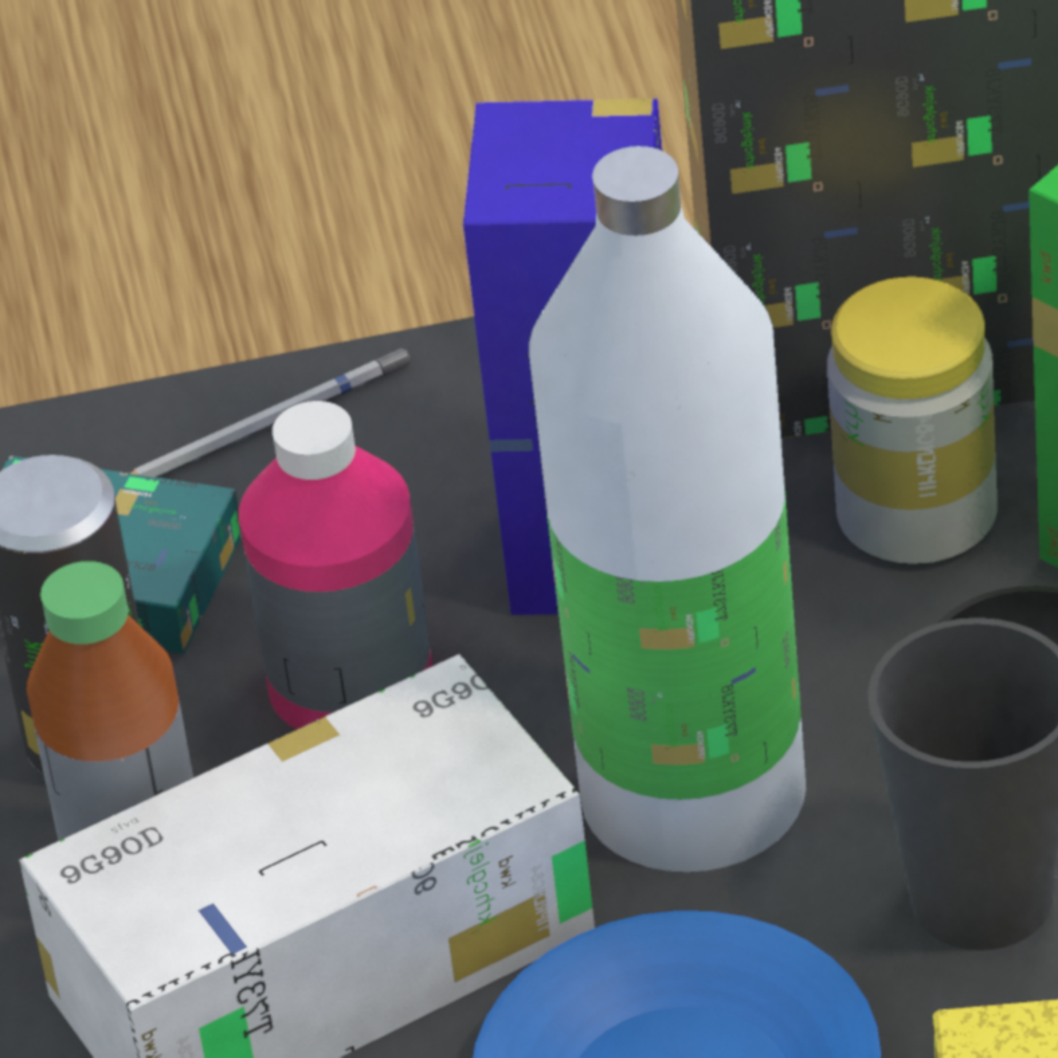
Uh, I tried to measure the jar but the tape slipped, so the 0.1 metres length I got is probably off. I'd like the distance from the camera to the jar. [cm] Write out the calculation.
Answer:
Real size: about 11.7 cm
Edge pixels: (906, 278), (917, 562)
Apparent size = sqrt((917 - 906)^2 + (562 - 278)^2) = 284 px
Focal length: about 5400 px
Depth = focal length * real size / apparent size = 5400 * 11.7 / 284 = 222.5 cm
